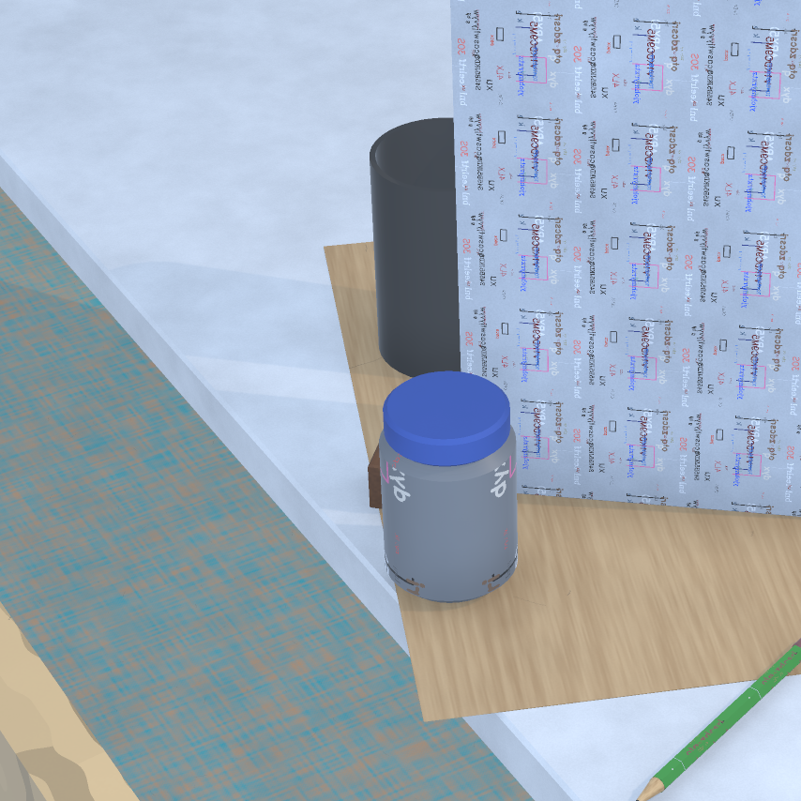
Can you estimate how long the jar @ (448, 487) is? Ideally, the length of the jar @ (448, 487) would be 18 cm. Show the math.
Depth ≈ 122.4 cm
Endpoints: (446, 371), (450, 602)
Apparent size = √((450 − 446)² + (602 − 371)²) = 231 px
Focal length ≈ 2680 px
Real size = depth × apparent size ÷ focal length = 122.4 × 231 ÷ 2680 = 10.6 cm
